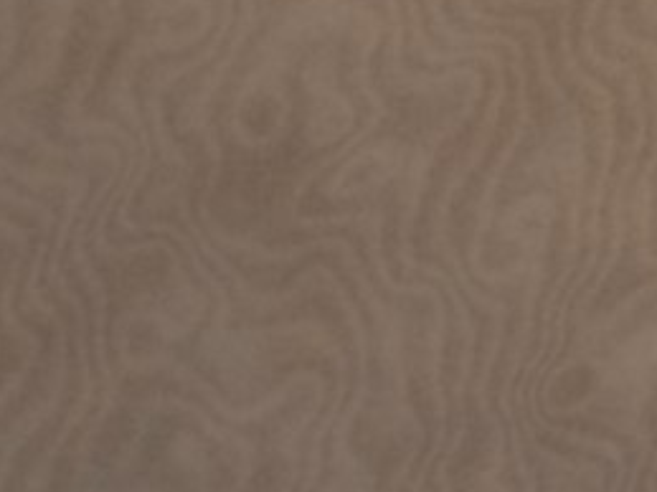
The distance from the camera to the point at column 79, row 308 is 128 centimeters.
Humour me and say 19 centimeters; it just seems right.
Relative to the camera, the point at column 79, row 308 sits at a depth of 128 centimeters.
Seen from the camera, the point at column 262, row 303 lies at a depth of 131 centimeters.
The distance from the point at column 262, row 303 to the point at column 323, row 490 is 6 centimeters.
